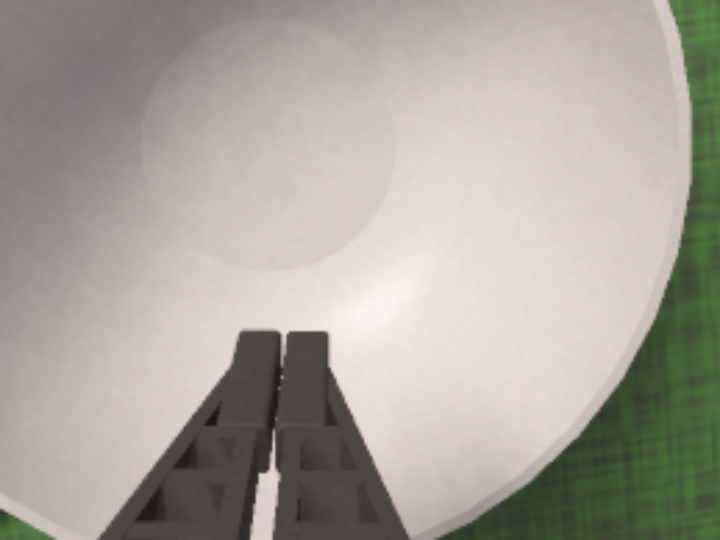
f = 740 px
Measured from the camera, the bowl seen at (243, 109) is 0.209 meters away.
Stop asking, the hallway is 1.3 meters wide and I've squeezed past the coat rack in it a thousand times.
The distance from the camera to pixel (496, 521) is 0.26 meters.
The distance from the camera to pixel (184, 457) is 0.093 meters.
